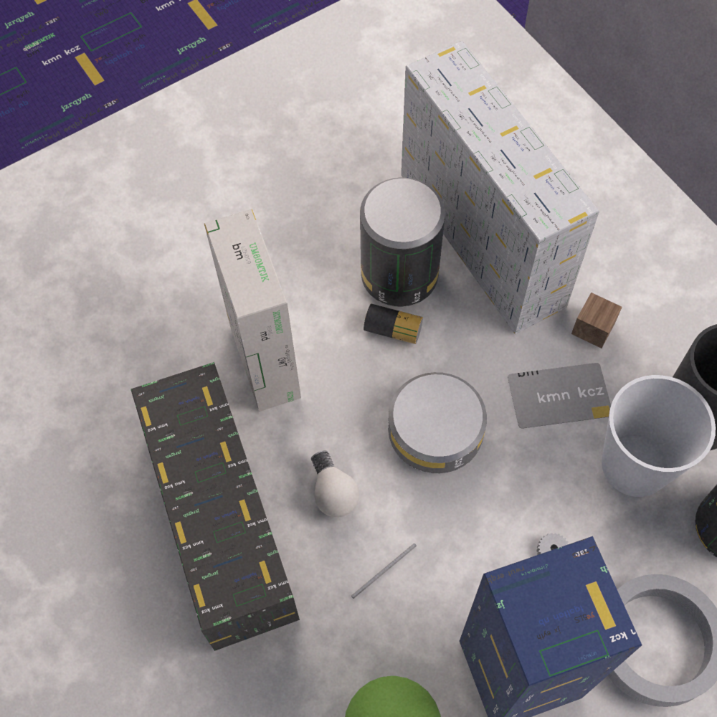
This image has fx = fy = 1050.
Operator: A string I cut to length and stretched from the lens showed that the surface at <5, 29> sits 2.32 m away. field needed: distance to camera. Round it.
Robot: 2.32 m
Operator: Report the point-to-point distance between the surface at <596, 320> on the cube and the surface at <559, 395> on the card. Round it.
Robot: around 0.08 m
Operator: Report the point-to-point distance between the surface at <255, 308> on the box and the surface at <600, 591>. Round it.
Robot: around 0.32 m
